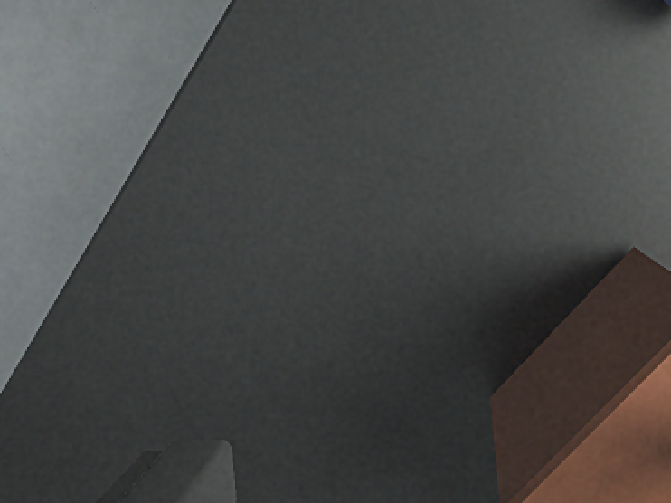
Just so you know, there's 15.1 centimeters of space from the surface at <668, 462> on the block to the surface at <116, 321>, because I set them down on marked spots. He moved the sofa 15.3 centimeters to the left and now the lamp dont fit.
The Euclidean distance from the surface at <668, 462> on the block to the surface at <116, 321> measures 15.1 centimeters.
